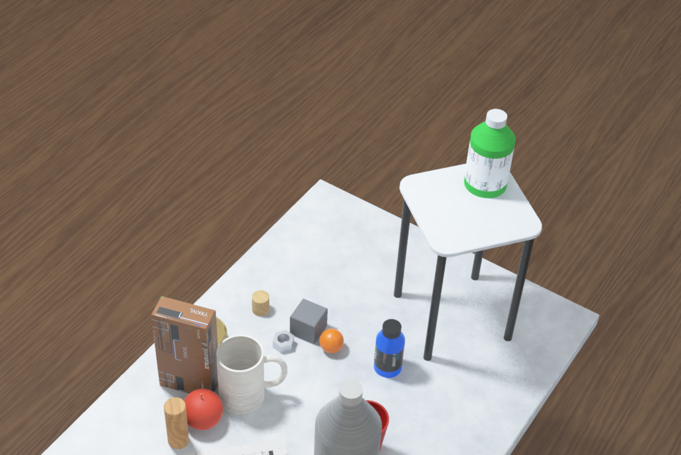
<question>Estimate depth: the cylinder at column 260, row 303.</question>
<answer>Around 1.92 m.</answer>
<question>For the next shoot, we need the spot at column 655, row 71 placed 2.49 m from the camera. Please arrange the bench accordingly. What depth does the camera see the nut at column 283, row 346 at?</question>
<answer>It's 1.88 m away.</answer>
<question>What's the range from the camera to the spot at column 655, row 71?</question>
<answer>It's roughly 3.5 m from the lens.</answer>
